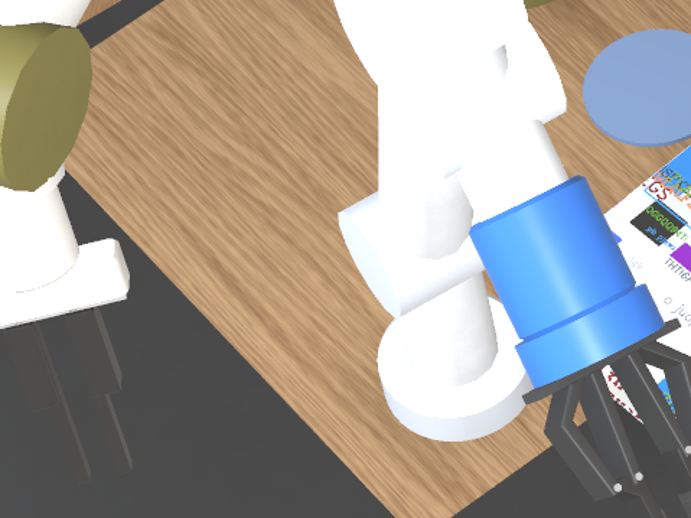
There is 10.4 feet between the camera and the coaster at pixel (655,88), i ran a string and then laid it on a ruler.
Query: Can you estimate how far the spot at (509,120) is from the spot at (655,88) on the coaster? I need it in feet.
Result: Straight line: 1.6 feet.
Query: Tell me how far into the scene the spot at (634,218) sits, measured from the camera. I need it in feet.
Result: The depth is 10.1 feet.
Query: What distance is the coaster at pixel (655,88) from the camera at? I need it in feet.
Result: The camera is 10.4 feet from the coaster at pixel (655,88).
